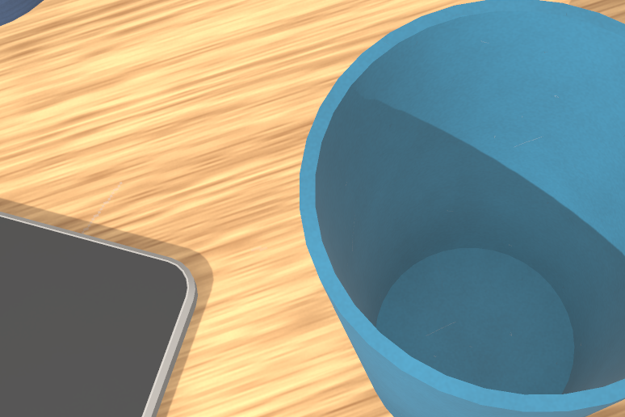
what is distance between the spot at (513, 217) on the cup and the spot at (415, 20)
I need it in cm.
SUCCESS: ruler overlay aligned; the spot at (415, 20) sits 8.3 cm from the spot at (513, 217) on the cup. 8.3 cm
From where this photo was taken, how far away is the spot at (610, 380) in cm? about 22.5 cm
